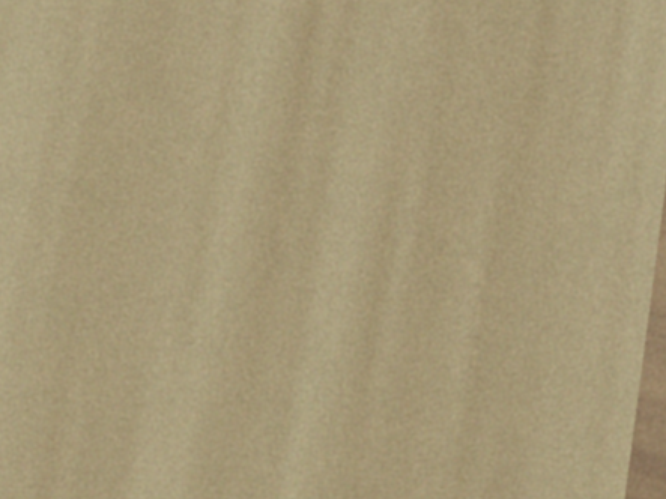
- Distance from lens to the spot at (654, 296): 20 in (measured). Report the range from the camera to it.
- 20 in
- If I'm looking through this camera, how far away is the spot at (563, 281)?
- about 6.7 in
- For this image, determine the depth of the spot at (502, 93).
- about 6.8 in
